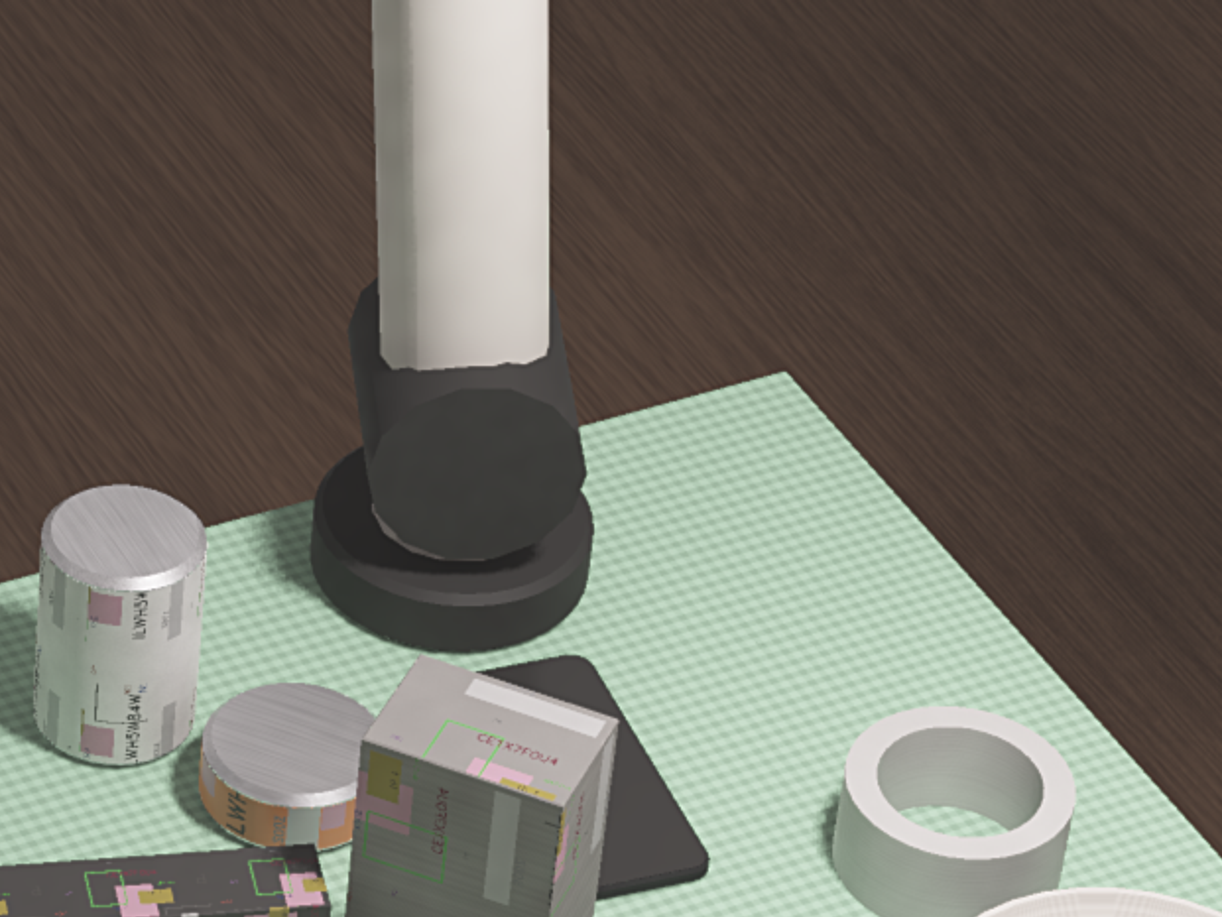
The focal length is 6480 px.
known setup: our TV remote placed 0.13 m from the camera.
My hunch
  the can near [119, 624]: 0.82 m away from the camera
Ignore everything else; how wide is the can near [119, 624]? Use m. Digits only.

0.07

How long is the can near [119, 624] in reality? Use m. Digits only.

0.13

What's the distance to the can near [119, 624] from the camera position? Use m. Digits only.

2.88

